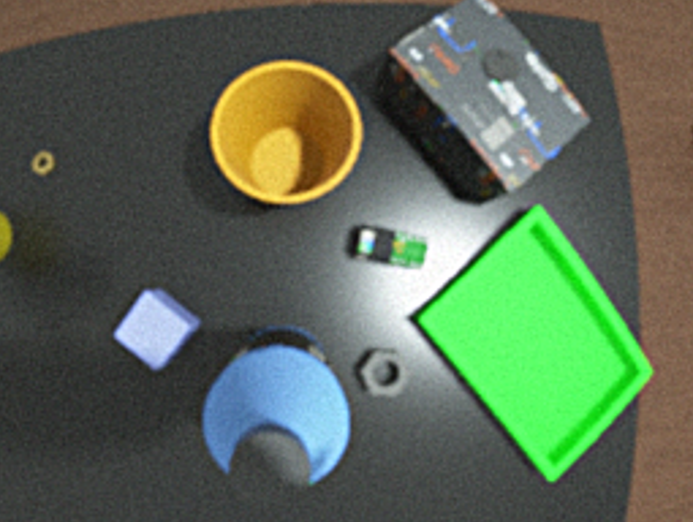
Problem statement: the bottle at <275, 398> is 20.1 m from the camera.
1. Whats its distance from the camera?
That 20.1 m doesn't fit this picture. I'd estimate 20.1 cm.
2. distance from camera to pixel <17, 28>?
111.3 cm
